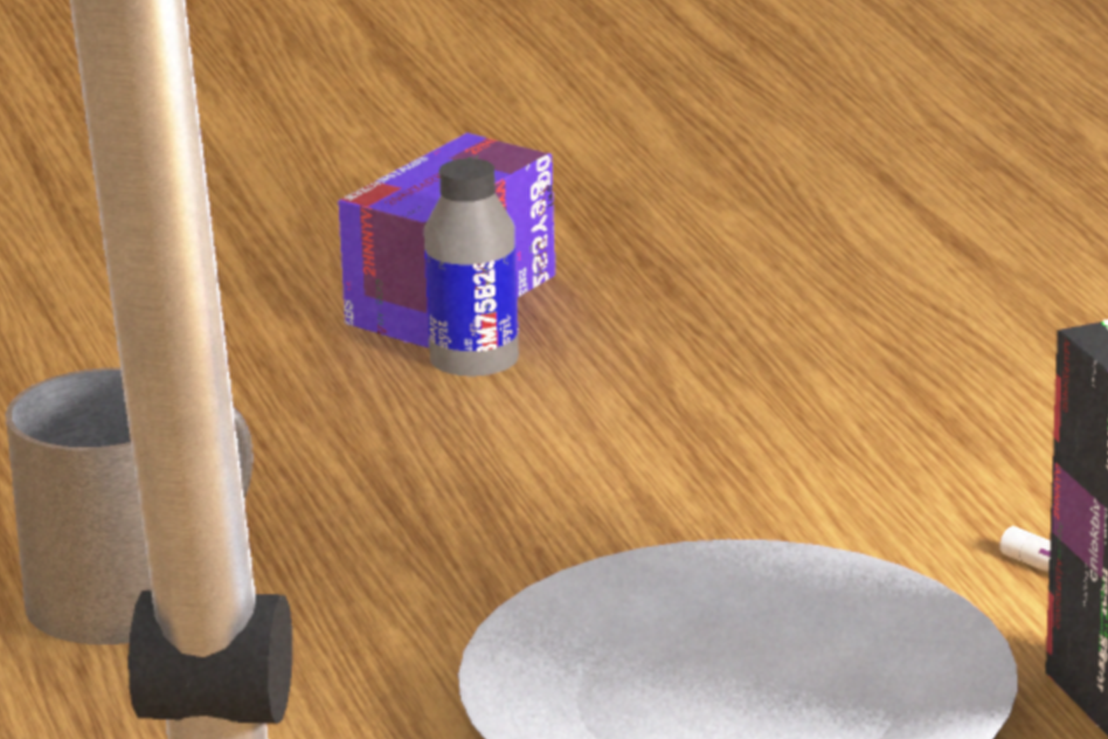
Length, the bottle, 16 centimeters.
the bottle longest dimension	16 centimeters
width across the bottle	7 centimeters
